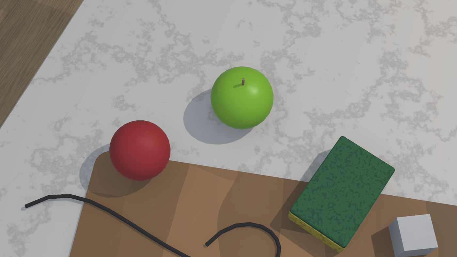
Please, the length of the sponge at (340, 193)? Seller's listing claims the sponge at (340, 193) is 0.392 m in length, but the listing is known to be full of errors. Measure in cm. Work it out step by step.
Depth ≈ 56.3 cm
Edges: (313, 235), (368, 152)
Apparent span = √((368 − 313)² + (235 − 152)²) = 100 px
Focal length ≈ 610 px
Real span = depth × apparent span / focal length = 56.3 × 100 / 610 = 9.2 cm
